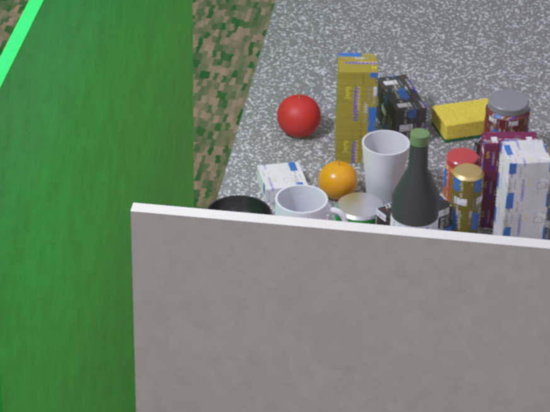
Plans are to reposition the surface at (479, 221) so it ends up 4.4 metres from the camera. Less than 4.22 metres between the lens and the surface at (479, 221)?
yes
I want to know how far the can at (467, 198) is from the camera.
Along the camera's viewing axis, the can at (467, 198) is 3.47 metres out.
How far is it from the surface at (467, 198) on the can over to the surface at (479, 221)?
A string stretched from the surface at (467, 198) on the can to the surface at (479, 221) would measure 0.07 metres.
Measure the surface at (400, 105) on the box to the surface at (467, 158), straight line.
The Euclidean distance from the surface at (400, 105) on the box to the surface at (467, 158) measures 0.24 metres.
